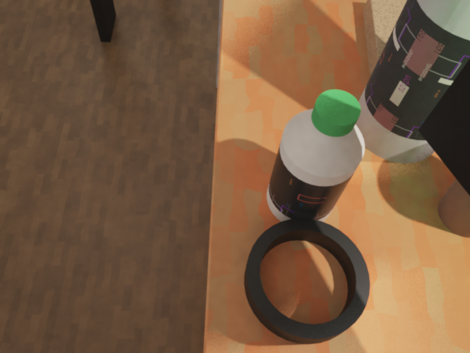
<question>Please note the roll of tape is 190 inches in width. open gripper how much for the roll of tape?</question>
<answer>I think there's been a mix-up: it looks like 4 inches, not 190 inches.</answer>
